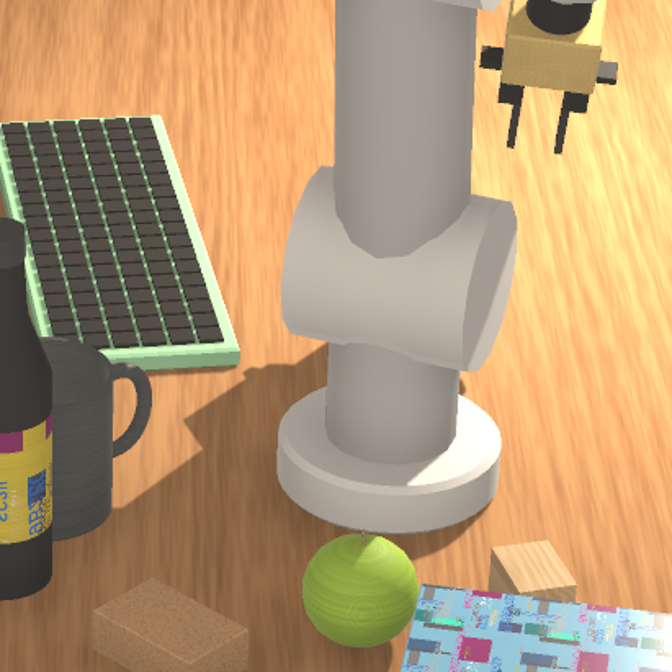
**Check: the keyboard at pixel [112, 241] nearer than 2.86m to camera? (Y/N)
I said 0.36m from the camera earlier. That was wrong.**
Y

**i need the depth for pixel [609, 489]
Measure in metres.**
2.13m

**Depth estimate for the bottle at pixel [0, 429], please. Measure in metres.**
1.93m

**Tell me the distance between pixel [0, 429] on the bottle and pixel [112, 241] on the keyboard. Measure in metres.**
0.45m

